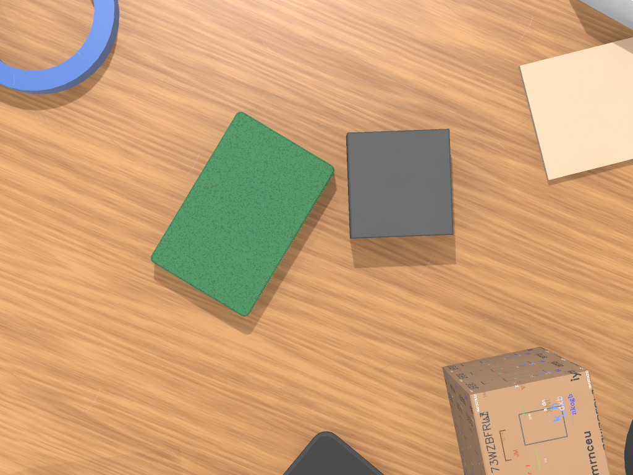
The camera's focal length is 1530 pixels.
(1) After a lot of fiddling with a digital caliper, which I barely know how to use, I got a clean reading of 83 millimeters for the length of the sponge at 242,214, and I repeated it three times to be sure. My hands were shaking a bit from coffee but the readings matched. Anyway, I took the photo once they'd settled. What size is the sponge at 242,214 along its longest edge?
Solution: 83 millimeters
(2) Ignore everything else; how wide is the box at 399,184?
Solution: 48 millimeters
